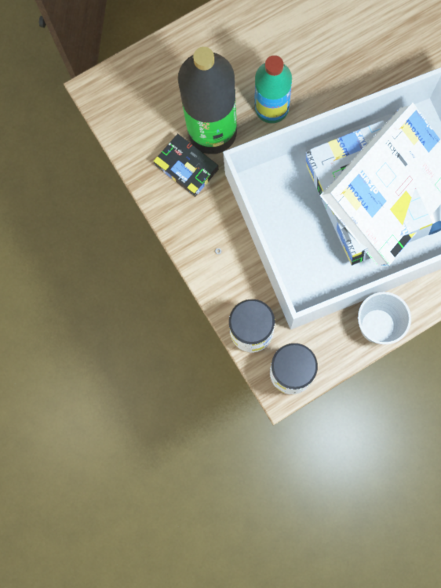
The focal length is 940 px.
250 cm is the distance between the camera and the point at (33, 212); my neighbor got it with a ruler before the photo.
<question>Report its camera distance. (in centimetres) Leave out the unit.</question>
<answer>250</answer>
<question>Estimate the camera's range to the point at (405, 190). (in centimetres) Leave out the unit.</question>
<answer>152</answer>
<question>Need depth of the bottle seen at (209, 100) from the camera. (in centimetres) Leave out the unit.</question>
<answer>143</answer>
